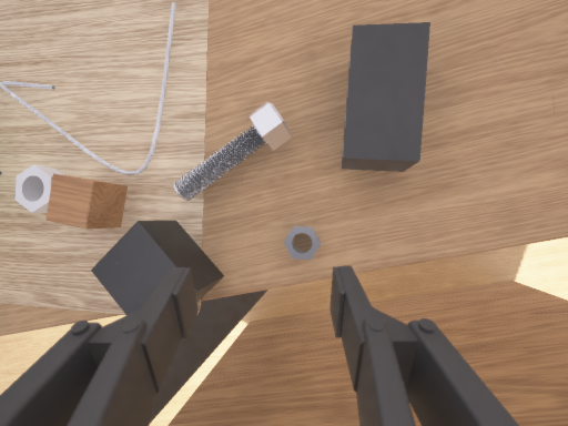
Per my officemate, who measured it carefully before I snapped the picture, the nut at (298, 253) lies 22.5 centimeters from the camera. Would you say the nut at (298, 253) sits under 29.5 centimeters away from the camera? Yes.
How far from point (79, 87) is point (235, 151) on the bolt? Approximately 18.6 centimeters.
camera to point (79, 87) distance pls Approximately 27.7 centimeters.
